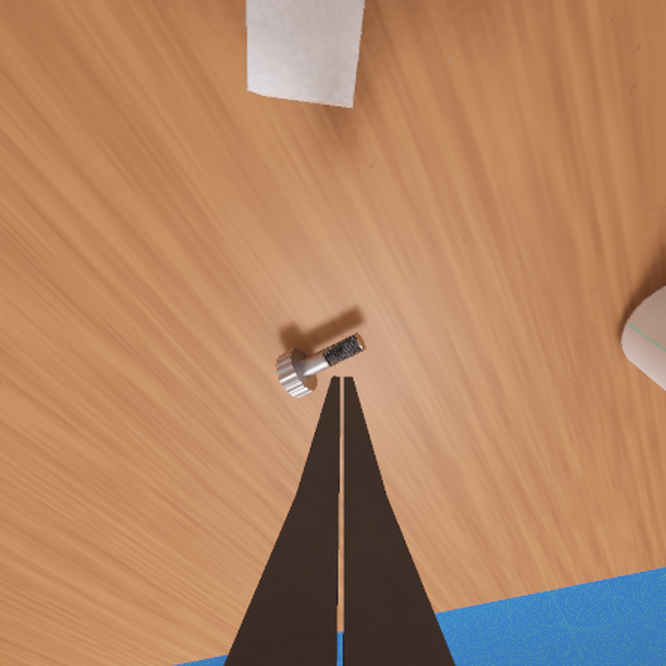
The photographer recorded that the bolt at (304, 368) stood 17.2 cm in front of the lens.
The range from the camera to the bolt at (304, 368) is 17.2 cm.
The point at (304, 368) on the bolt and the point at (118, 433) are 14.1 cm apart.
